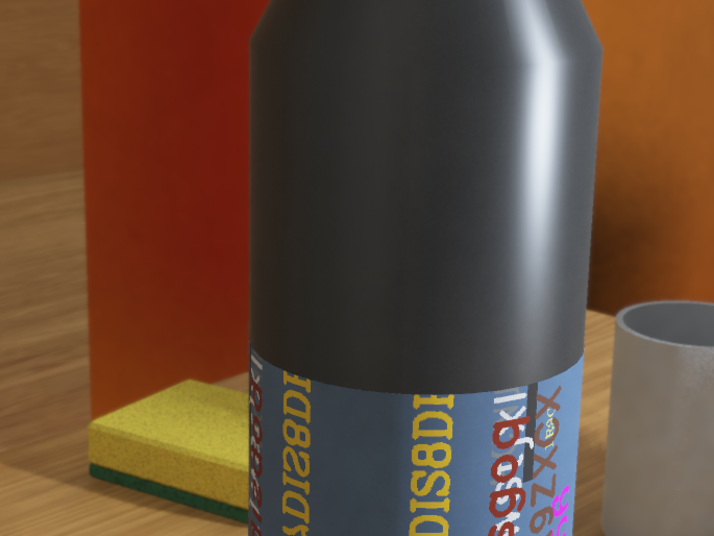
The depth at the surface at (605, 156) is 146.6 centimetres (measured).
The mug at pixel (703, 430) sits 49.9 centimetres from the camera.
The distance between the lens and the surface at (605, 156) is 146.6 centimetres.
